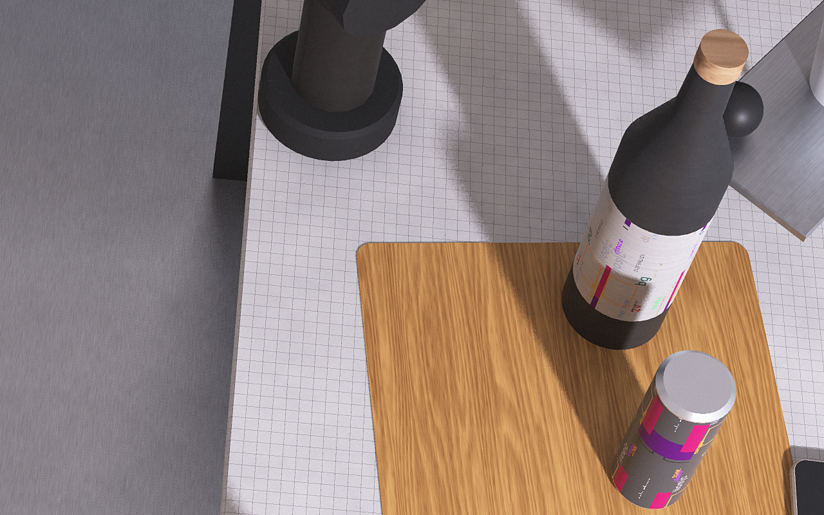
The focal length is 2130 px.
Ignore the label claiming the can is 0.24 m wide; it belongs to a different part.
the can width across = 0.05 m
